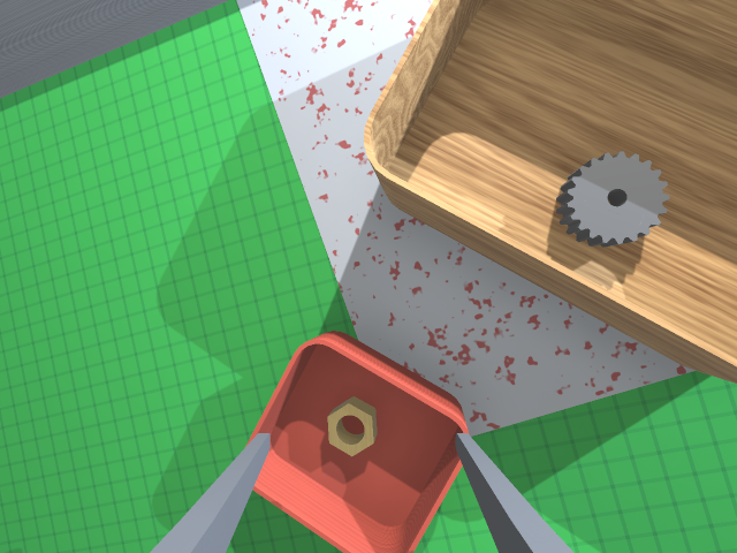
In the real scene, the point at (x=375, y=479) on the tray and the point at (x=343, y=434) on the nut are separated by 1.7 inches, point to point.
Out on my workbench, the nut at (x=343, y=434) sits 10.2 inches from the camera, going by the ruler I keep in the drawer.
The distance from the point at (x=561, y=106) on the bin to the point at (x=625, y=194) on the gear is 3 inches.
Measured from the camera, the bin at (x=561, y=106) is 9.7 inches away.
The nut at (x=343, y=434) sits 10.2 inches from the camera.
